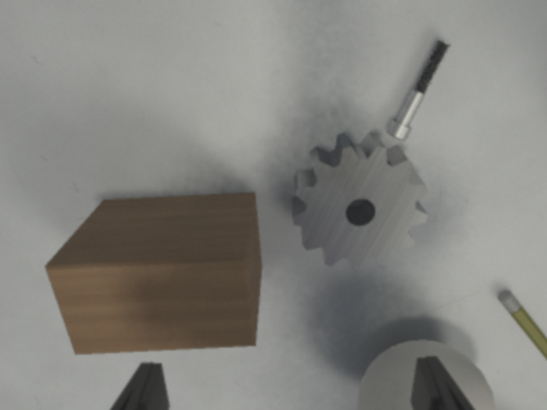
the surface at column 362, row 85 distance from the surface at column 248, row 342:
11.3 centimetres
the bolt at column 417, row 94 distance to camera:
19.2 centimetres
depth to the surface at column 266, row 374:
26 centimetres
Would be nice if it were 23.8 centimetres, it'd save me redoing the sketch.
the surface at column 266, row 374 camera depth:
26 centimetres
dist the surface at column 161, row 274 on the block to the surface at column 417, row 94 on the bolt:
12.2 centimetres
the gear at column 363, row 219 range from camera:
20.4 centimetres
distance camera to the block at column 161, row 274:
16.4 centimetres
